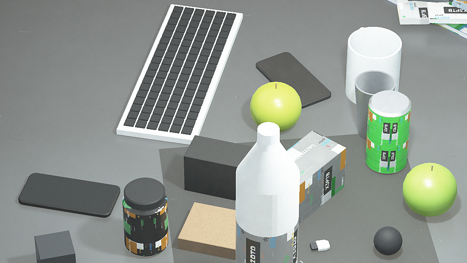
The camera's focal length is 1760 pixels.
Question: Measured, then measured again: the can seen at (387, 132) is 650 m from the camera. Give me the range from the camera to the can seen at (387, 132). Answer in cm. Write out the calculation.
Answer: 650 m can't be right, so I'll go by the picture.
True size ≈ 13.3 cm
Opposite edges: (385, 173), (390, 90)
Size in pixels = √((390 - 385)² + (173 - 90)²) = 83 px
Distance from the camera = focal length · true size / size in pixels = 1760 · 13.3 / 83 = 282.0 cm
